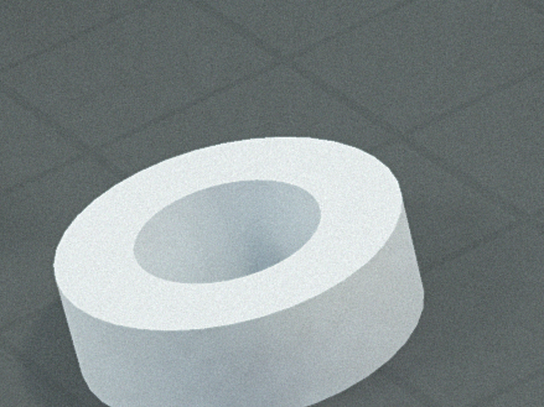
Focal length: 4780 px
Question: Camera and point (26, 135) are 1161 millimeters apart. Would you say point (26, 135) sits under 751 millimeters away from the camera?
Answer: No.

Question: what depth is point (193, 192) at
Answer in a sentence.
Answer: That's 1069 millimeters.

